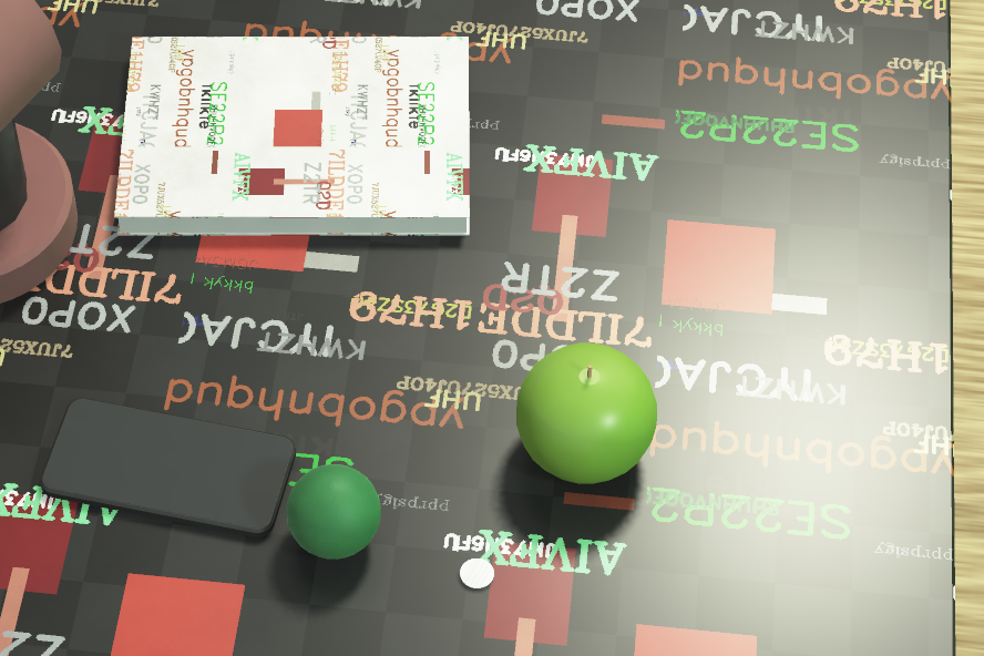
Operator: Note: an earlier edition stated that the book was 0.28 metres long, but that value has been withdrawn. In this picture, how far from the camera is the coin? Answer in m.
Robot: roughly 1.47 metres
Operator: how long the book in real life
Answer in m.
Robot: roughly 0.22 metres
